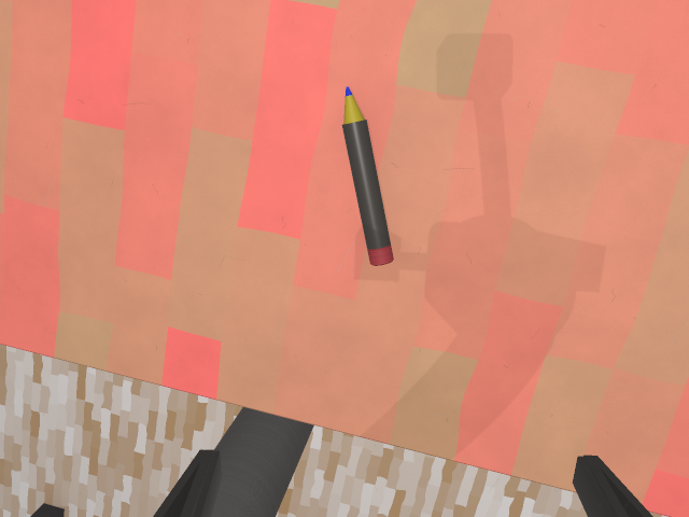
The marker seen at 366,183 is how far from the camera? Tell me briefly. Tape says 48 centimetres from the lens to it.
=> The depth is 48 centimetres.
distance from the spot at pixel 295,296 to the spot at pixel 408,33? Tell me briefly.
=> It comes to 23.7 centimetres.
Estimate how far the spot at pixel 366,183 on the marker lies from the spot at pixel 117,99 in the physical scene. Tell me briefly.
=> I get 22.8 centimetres.
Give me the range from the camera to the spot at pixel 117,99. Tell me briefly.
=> The depth is 51.8 centimetres.
